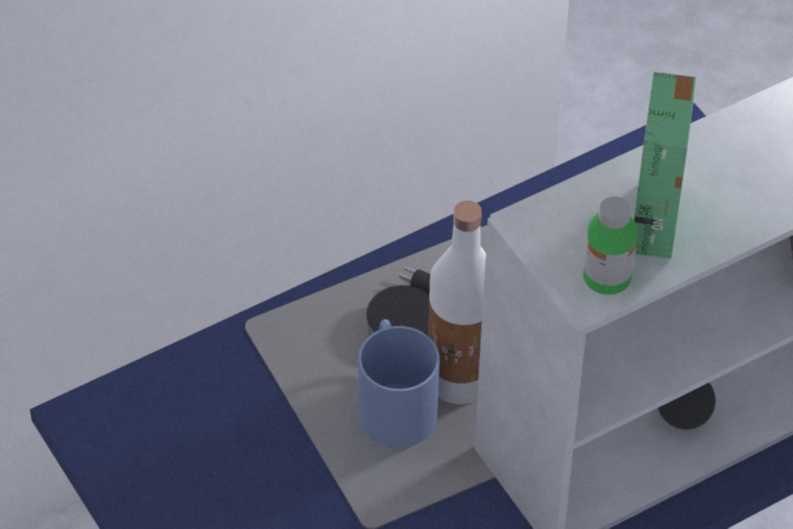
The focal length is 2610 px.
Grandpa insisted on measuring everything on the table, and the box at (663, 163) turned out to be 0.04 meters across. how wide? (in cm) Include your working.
Physical size ≈ 4.0 cm (from the question)
There's nothing to calculate: the width is 4.0 cm.
